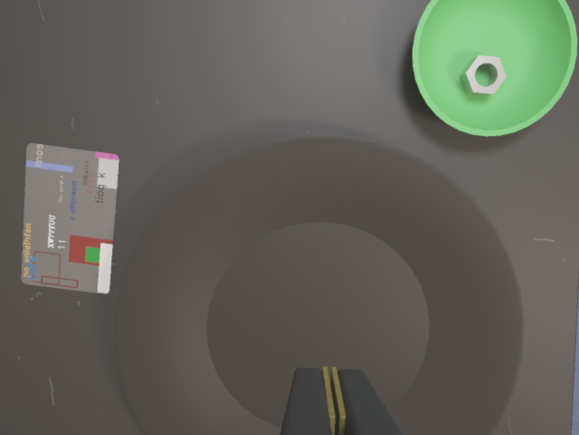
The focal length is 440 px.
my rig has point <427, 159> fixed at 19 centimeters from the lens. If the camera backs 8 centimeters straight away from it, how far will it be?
27 centimeters

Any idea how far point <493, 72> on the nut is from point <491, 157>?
3.5 centimeters

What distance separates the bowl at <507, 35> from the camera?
17.9 centimeters

